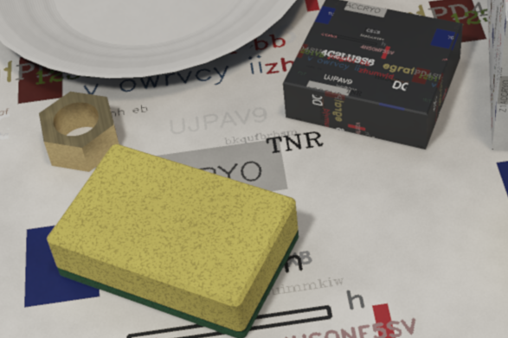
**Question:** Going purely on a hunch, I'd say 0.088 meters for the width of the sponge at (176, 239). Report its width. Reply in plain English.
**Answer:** Something like 0.073 meters.

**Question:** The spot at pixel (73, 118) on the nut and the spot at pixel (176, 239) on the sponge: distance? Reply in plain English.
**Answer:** roughly 0.126 meters

